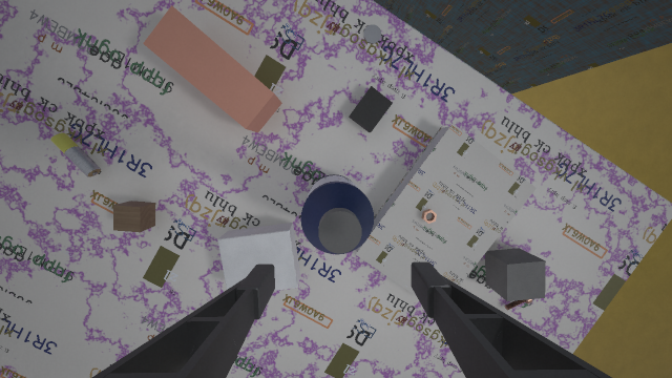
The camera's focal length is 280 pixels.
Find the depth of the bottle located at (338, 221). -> 19.4 centimeters.
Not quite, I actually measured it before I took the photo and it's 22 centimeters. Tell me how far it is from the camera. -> 22 centimeters.
